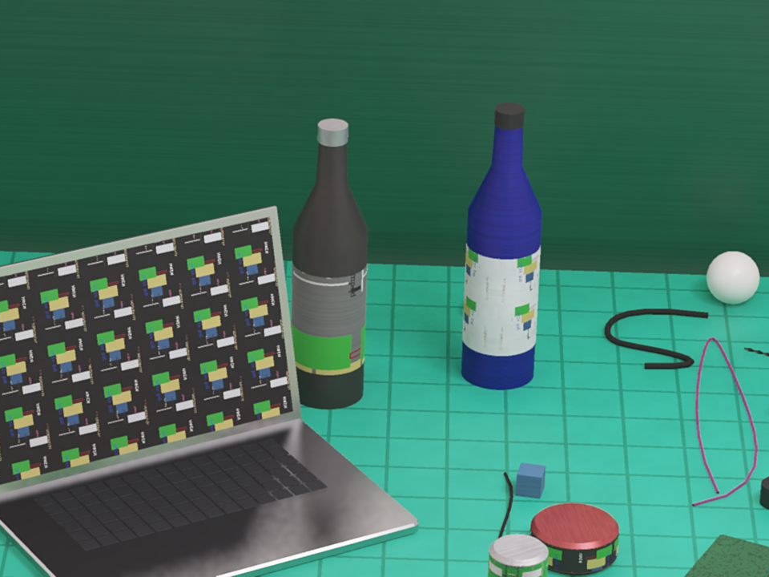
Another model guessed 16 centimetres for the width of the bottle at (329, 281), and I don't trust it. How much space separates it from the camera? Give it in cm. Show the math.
Physical span ≈ 7.4 cm
Edge pixels: (292, 263), (366, 265)
Span in the image = √((366 - 292)² + (265 - 263)²) = 74 px
Focal length ≈ 3860 px
Distance from the camera = focal length · physical span / span in the image = 3860 · 7.4 / 74 = 386.0 cm
